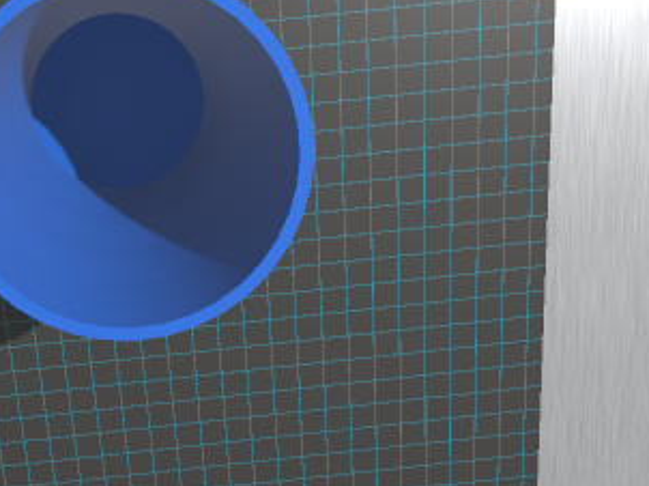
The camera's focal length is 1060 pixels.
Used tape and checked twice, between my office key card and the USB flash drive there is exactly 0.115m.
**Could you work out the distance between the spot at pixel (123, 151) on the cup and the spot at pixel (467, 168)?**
0.103m

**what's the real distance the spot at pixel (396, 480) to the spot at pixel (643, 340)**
0.09m

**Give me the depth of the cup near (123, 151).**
0.302m

